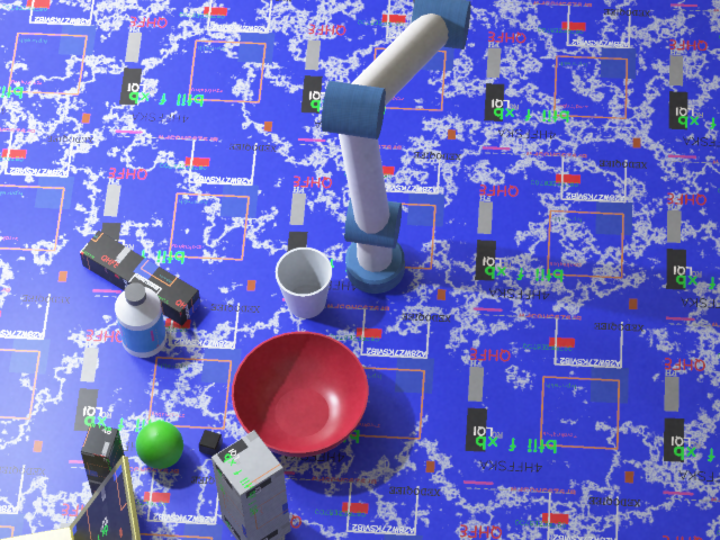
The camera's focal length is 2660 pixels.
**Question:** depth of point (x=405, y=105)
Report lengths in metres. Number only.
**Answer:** 4

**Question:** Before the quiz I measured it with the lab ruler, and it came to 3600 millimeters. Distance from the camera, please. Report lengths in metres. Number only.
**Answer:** 3.6

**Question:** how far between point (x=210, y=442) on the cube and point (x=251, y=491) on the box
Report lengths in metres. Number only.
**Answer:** 0.21

